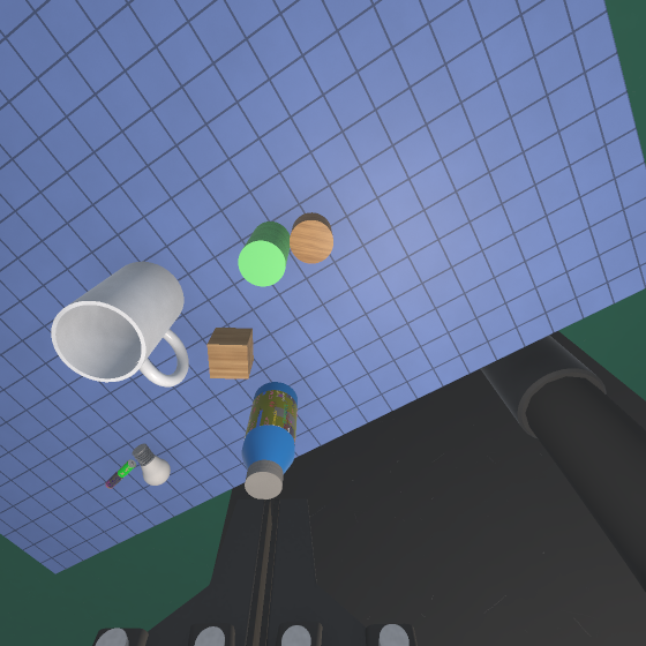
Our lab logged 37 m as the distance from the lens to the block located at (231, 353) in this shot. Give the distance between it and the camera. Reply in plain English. That 37 m doesn't fit this picture. I'd estimate 37 centimetres.
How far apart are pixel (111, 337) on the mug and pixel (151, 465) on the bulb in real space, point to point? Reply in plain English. Estimated: 16 centimetres.
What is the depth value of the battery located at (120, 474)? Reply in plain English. The camera is 46 centimetres from the battery located at (120, 474).
